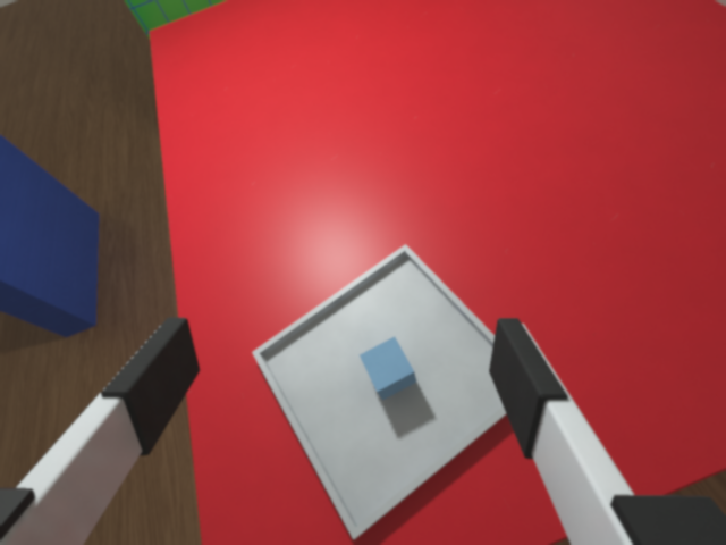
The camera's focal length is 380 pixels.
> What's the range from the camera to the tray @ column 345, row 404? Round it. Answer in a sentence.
In camera coordinates, the tray @ column 345, row 404 has a depth of 44 centimeters.
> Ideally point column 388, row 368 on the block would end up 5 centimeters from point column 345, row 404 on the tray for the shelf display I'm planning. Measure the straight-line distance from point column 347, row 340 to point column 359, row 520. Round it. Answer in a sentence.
The straight-line distance between point column 347, row 340 and point column 359, row 520 is 19 centimeters.
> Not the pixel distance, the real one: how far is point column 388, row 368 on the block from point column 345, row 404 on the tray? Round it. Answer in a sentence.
The direct distance between point column 388, row 368 on the block and point column 345, row 404 on the tray works out to 8 centimeters.
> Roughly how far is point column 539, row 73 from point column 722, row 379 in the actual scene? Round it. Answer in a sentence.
The direct distance between point column 539, row 73 and point column 722, row 379 works out to 52 centimeters.
